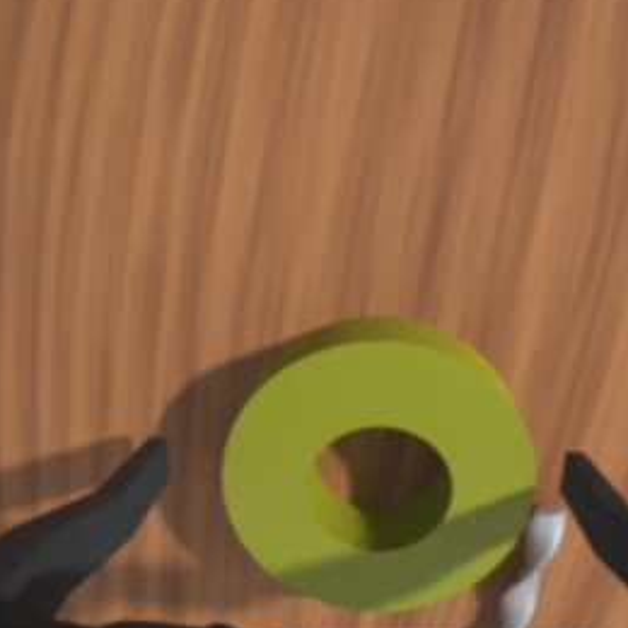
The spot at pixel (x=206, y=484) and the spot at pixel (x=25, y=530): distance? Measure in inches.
2.5 inches
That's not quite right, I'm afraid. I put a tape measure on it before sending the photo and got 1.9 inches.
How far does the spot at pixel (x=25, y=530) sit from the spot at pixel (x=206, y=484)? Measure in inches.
1.9 inches
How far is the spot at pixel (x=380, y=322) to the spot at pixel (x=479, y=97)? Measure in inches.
1.6 inches
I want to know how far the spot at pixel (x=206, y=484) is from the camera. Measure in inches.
4.8 inches
